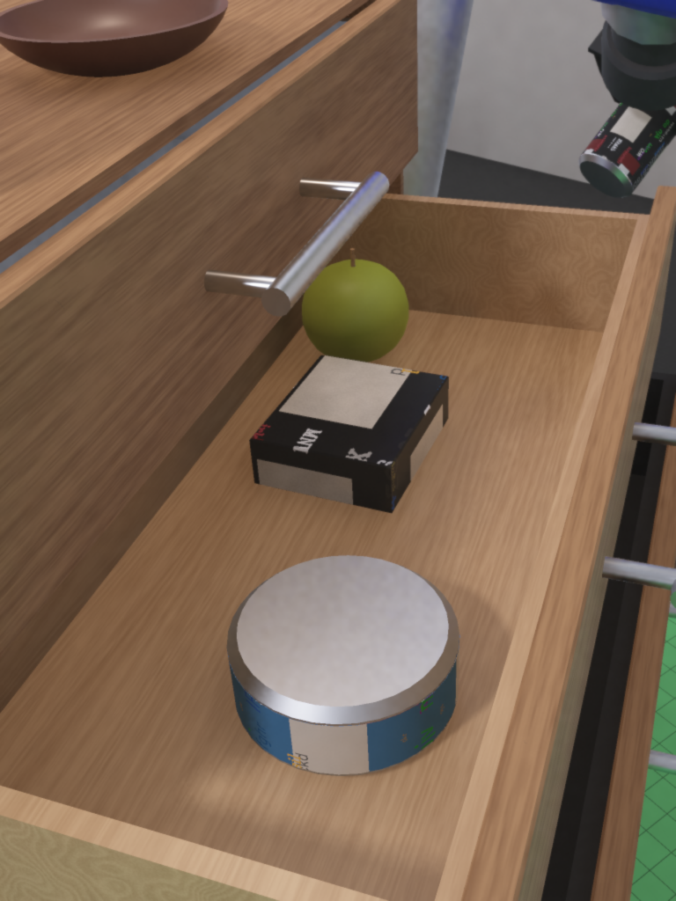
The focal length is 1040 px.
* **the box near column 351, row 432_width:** 3.2 in
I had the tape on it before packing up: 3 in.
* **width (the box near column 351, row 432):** 3 in
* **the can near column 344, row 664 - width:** 3 in
